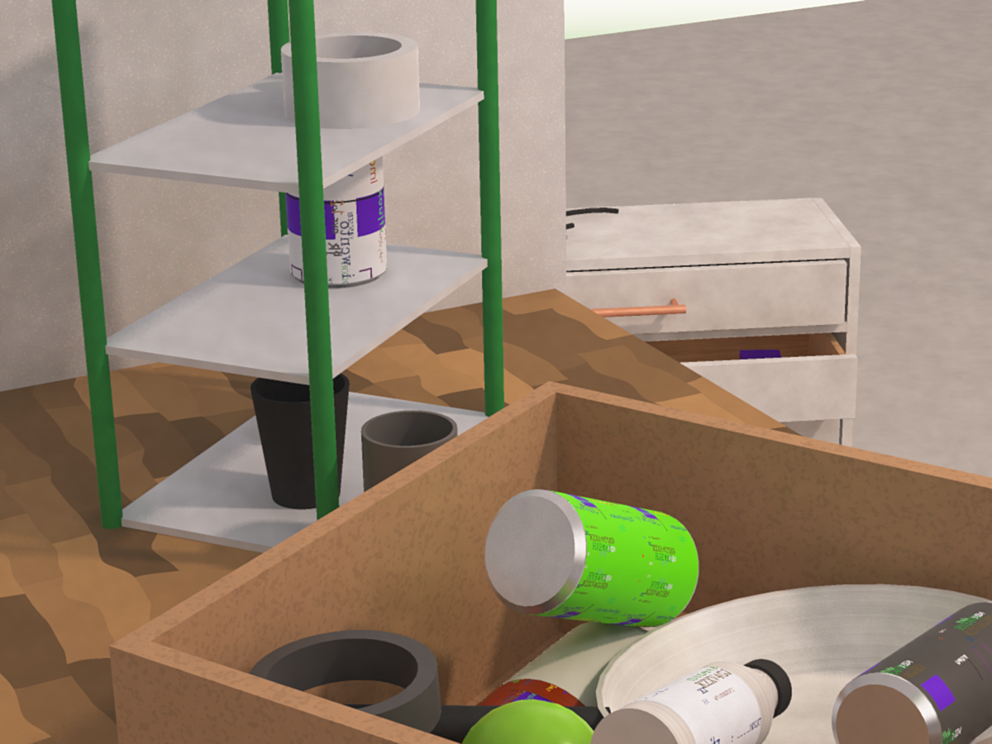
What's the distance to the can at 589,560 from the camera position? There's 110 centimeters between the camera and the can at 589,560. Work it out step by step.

Depth ~ 110.0 cm (your figure)
There's nothing to calculate: the depth is 110.0 cm.
